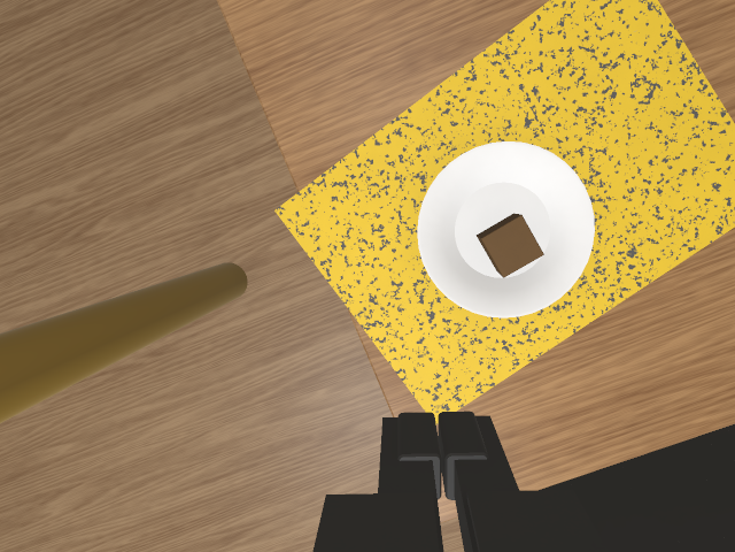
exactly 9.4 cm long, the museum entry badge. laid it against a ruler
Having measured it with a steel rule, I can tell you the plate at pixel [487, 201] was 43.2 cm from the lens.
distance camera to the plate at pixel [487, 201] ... 43.2 cm
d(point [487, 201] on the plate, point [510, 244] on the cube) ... 5.4 cm
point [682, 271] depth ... 42.8 cm
